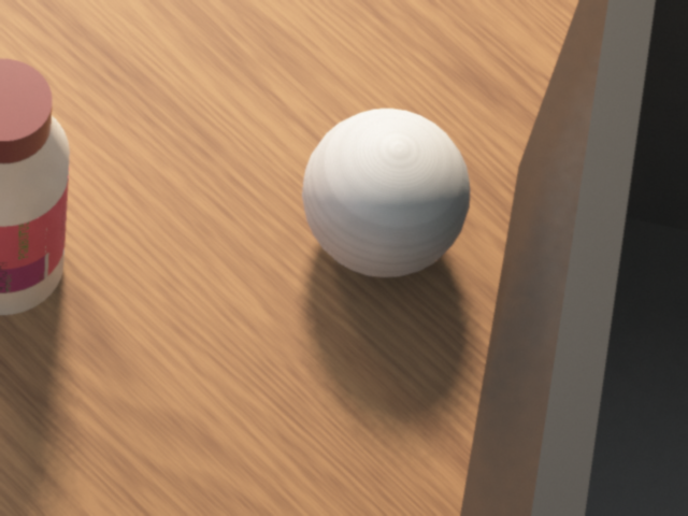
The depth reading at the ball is 763 mm.
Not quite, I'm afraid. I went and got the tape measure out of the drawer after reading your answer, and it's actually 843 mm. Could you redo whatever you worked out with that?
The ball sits 843 mm from the camera.
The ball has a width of 62 mm.
